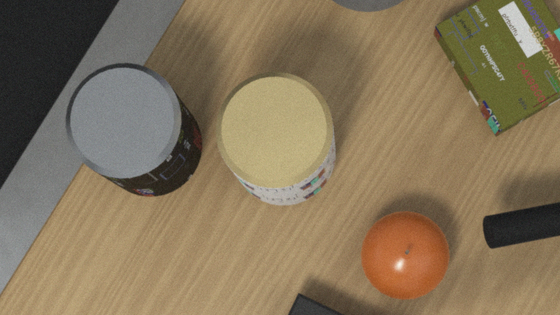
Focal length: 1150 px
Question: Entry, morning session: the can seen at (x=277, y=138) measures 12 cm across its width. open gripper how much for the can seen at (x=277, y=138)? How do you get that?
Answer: Physical size = 12.0 cm (given)
Answer: 12.0 cm
